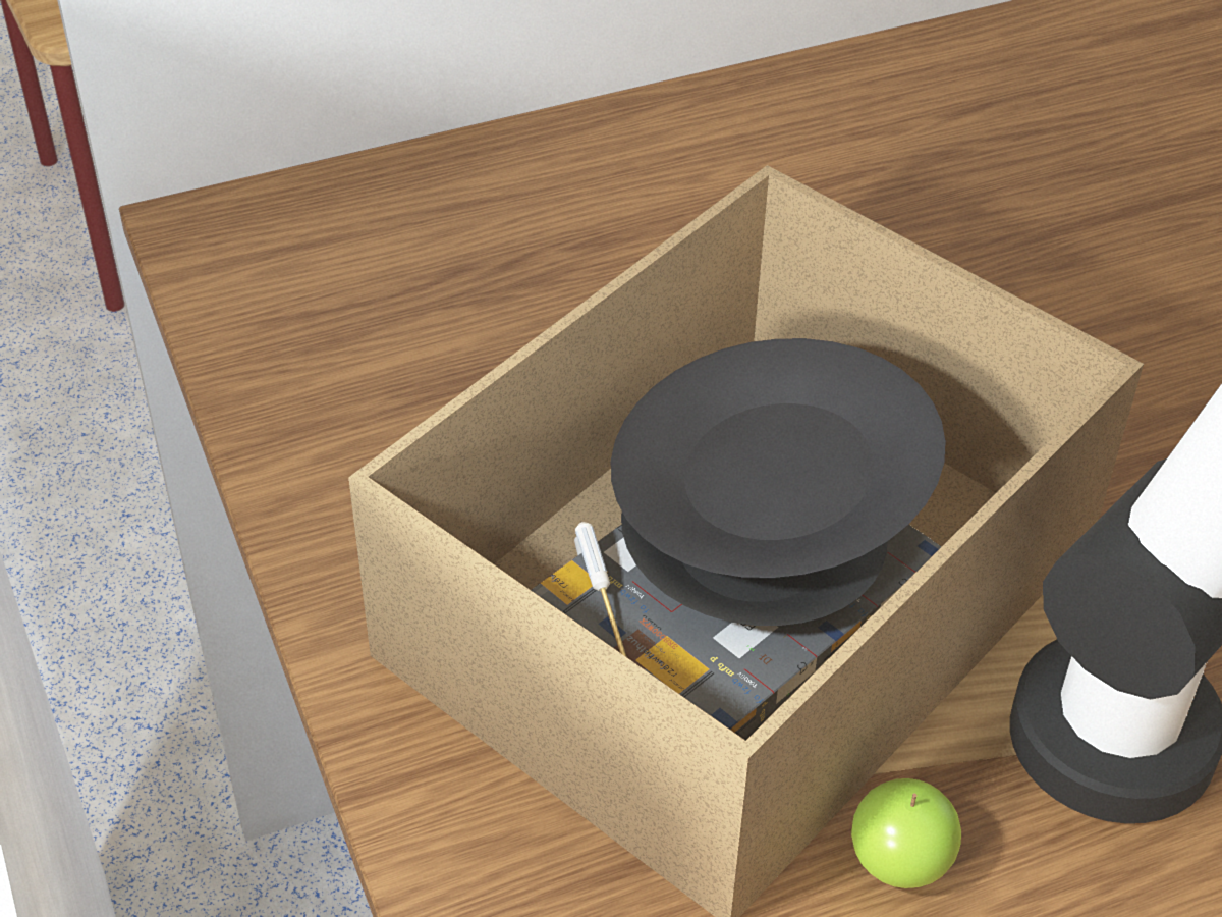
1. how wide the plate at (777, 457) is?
Roughly 0.21 m.
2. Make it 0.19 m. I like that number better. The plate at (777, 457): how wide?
Roughly 0.21 m.
